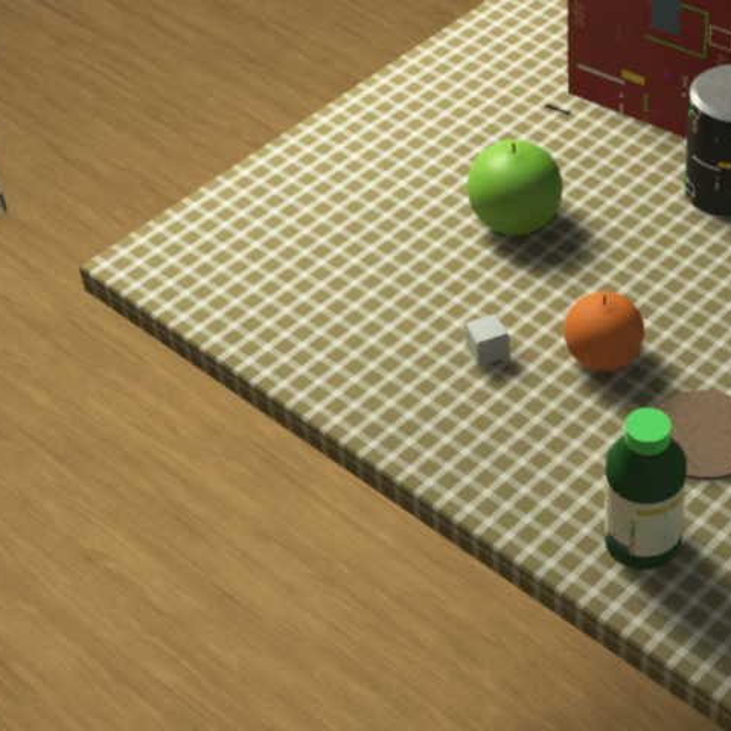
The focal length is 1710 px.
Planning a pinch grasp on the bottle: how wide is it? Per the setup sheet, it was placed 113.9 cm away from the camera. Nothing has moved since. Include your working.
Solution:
Distance from the camera ≈ 113.9 cm (as stated)
Edge pixels: (605, 488), (684, 488)
Apparent size = 684 - 605 = 79 px
True size = distance from the camera × apparent size / focal length = 113.9 × 79 / 1710 = 5.3 cm
